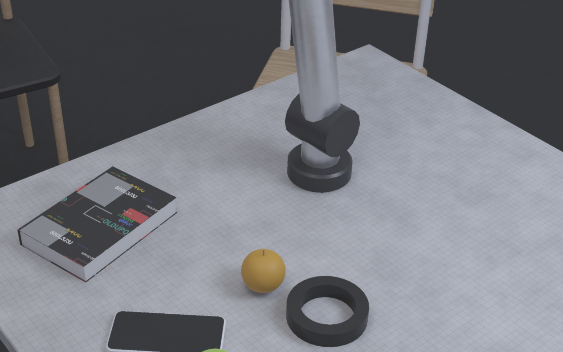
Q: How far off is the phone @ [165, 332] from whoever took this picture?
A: 1192 mm.
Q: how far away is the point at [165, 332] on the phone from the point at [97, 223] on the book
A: 231 mm.
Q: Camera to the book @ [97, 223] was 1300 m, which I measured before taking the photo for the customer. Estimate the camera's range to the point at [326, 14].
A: 1268 mm.
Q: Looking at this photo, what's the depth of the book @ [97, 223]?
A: I think there's been a mix-up: it looks like 1335 mm, not 1300 m.
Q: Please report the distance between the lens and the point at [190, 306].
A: 1244 mm.
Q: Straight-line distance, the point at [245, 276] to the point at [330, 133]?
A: 279 mm.
